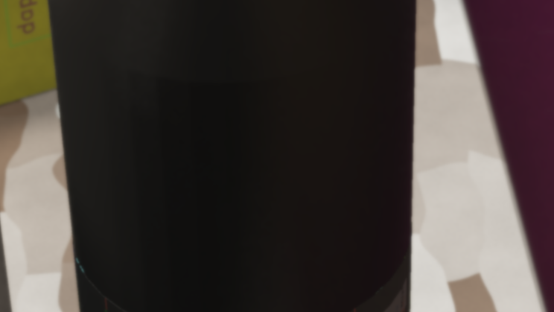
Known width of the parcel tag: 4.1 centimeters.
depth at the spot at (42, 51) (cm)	87.3
